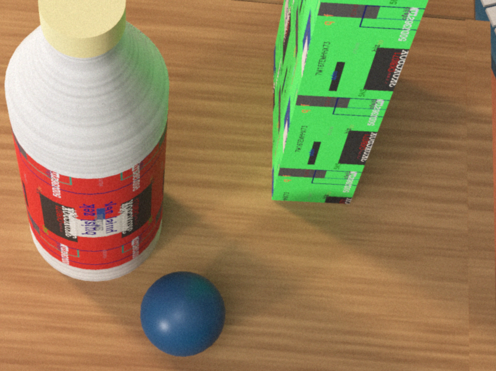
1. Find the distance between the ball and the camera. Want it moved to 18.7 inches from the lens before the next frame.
21.9 inches
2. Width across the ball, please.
1.5 inches
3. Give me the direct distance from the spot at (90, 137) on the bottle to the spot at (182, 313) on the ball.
4.5 inches
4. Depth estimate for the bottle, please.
18.6 inches
